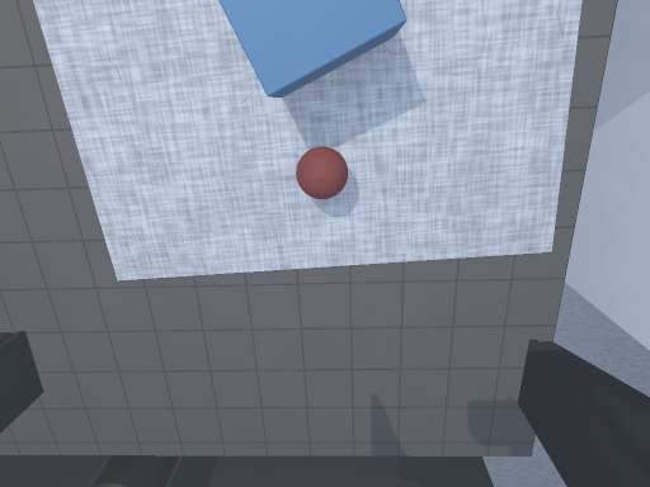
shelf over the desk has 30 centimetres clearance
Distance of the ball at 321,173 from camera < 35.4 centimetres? yes
